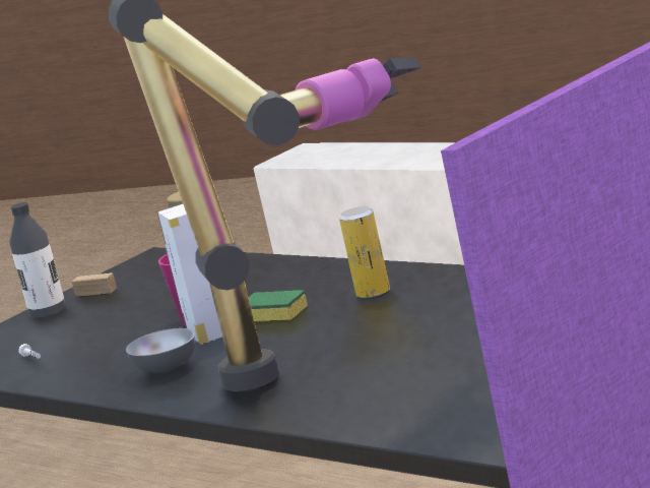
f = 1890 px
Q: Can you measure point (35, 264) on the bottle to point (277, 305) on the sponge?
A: ~0.5 metres
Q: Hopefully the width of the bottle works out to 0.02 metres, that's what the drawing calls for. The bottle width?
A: ~0.06 metres
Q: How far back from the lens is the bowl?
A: ~2.82 metres
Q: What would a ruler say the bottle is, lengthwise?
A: ~0.19 metres
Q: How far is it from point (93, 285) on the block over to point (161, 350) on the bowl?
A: ~0.44 metres
